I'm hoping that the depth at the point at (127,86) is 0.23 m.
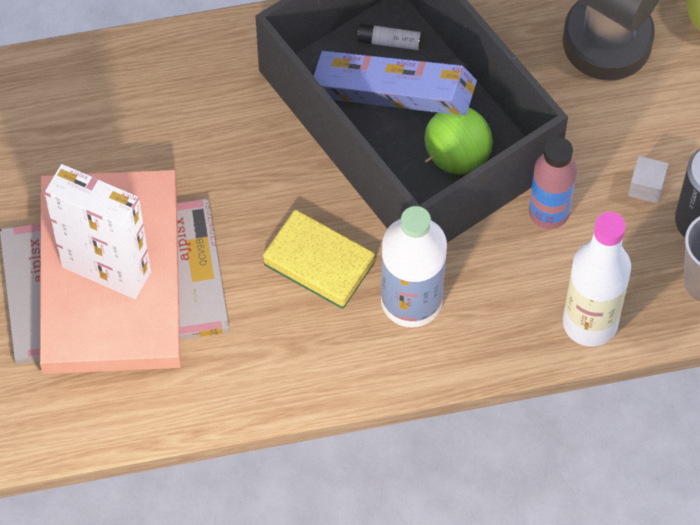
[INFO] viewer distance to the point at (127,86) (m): 2.84
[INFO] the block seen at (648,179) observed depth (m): 2.75
